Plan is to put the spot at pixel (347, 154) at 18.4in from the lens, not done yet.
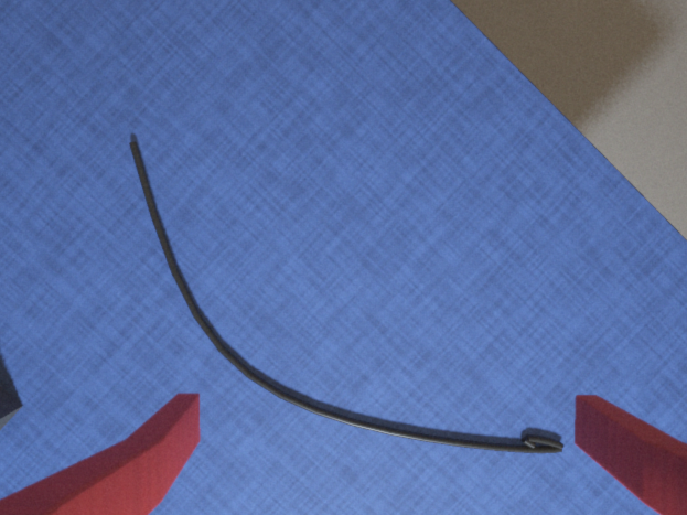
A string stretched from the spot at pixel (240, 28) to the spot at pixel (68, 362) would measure 10.4in.
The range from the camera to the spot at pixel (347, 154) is 10.7in.
